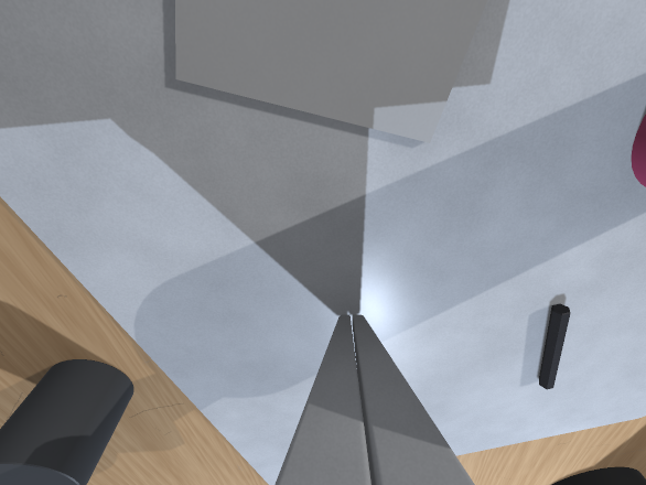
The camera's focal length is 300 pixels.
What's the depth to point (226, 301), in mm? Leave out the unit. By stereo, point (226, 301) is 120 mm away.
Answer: 120
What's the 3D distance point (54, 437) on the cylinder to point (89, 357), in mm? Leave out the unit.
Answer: 32
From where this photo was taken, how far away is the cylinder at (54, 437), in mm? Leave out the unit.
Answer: 110
